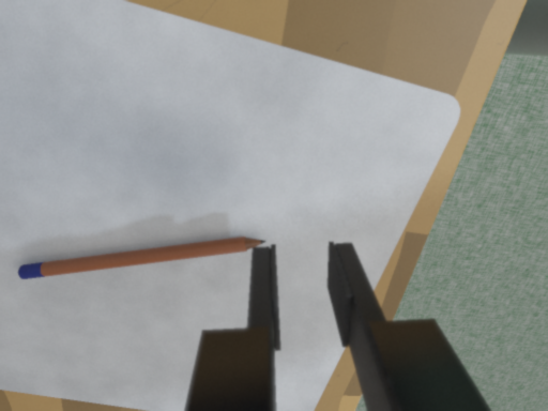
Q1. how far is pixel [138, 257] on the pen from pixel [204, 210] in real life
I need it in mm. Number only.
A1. 46

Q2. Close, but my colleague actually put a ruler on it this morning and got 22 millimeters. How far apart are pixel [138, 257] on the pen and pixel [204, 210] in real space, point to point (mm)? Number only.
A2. 22

